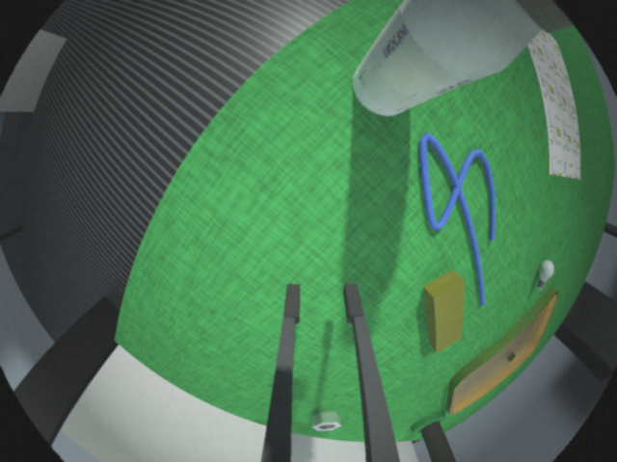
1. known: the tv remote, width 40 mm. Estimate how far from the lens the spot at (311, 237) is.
144 mm.
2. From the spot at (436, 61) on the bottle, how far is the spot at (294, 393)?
309 mm.
